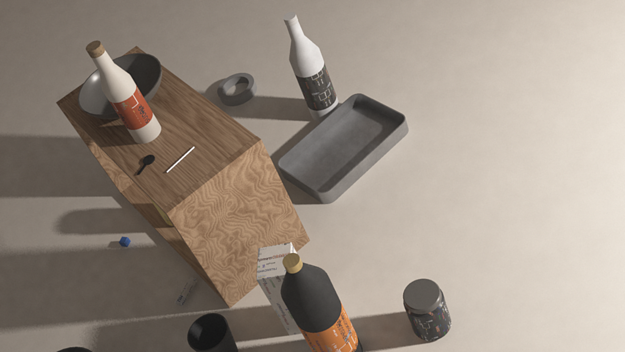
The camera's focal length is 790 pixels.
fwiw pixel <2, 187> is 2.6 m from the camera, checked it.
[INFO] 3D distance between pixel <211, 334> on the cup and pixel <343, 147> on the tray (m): 0.67
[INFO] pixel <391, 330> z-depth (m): 1.82
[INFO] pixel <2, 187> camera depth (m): 2.6
